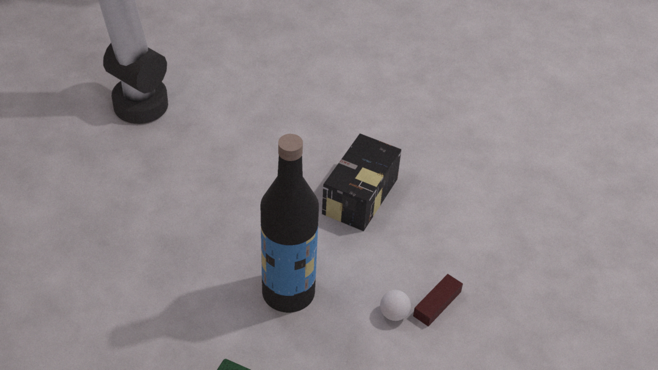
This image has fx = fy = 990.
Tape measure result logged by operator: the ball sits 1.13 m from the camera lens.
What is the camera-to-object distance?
Depth: 1.13 m.
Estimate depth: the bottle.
It's 1.05 m away.
